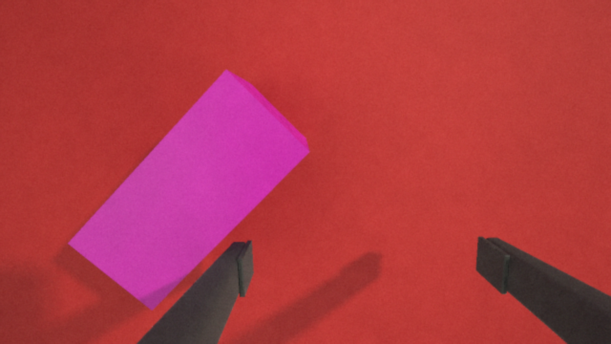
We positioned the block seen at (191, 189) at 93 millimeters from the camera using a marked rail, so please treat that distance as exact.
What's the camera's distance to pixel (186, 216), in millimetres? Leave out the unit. 95
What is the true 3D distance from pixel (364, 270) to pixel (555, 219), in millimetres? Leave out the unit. 90
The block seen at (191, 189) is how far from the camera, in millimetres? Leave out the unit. 93
